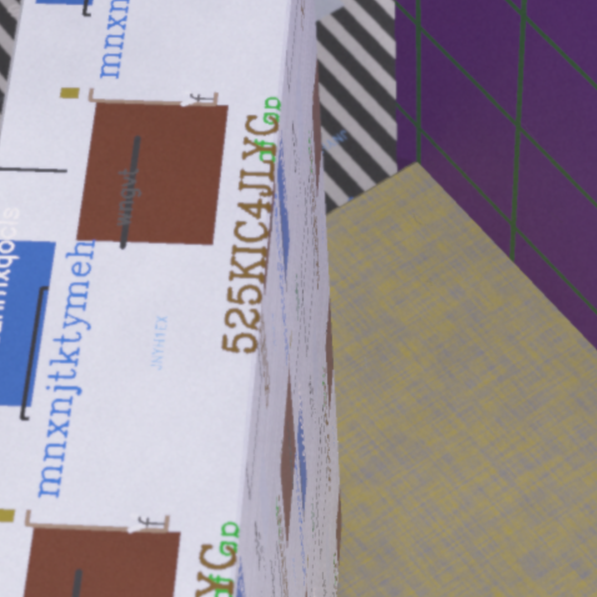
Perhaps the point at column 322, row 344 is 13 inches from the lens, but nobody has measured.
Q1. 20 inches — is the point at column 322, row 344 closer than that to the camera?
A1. no

